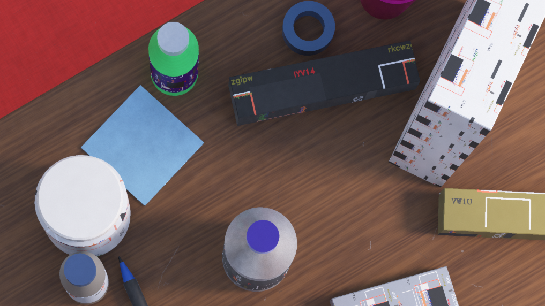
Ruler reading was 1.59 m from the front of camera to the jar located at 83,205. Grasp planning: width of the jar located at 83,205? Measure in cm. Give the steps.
Depth = 159.0 cm (your figure)
Opposite edges: (39, 221), (126, 192)
Apparent size = √((126 − 39)² + (221 − 192)²) = 92 px
Focal length ≈ 1680 px
Real size = depth × apparent size / focal length = 159.0 × 92 / 1680 = 8.7 cm
